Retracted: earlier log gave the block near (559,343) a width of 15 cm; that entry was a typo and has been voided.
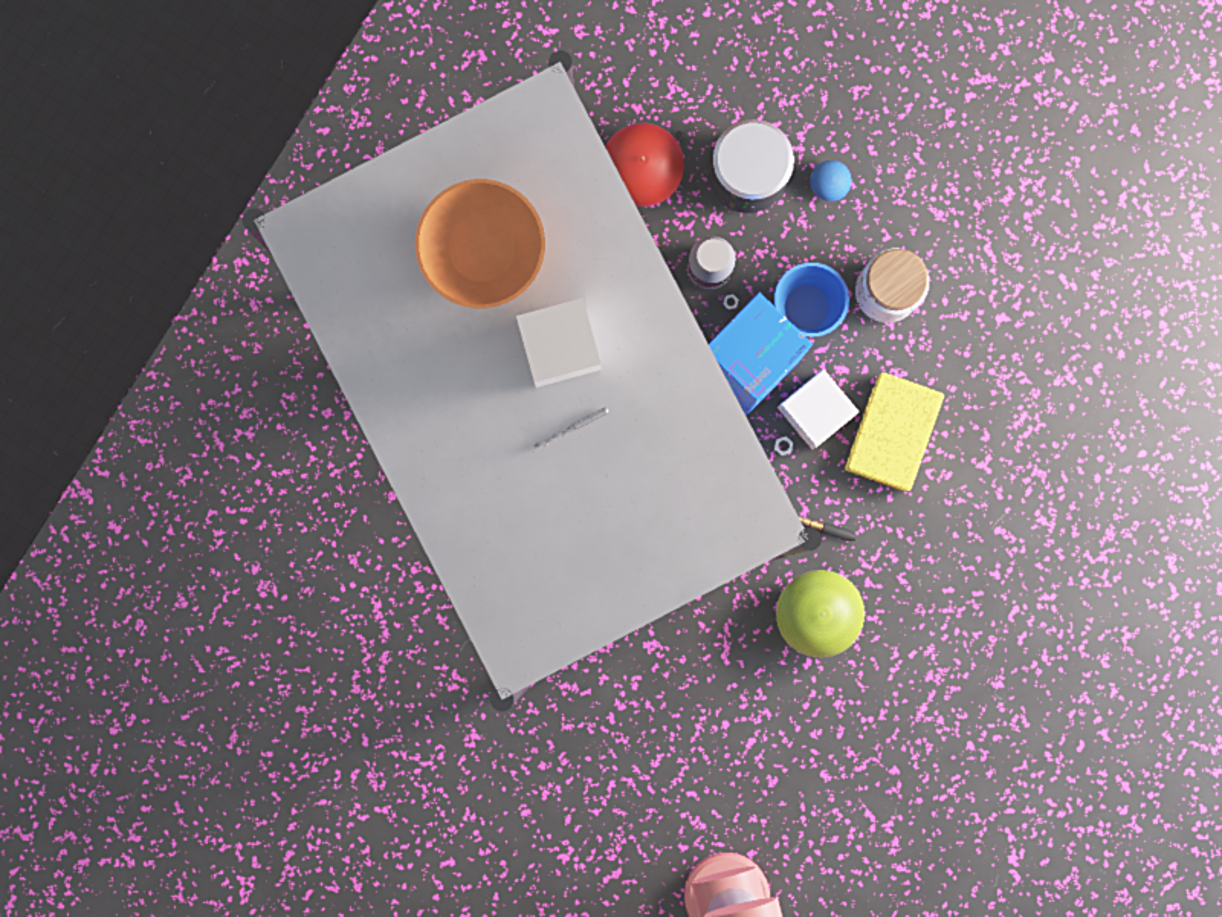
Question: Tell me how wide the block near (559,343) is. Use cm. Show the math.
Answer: Distance from the camera ≈ 220.9 cm
Edge pixels: (526, 351), (592, 333)
Span in the image = √((592 - 526)² + (351 - 333)²) = 68 px
Focal length ≈ 3000 px
True span = distance from the camera · span in the image / focal length = 220.9 · 68 / 3000 = 5.0 cm
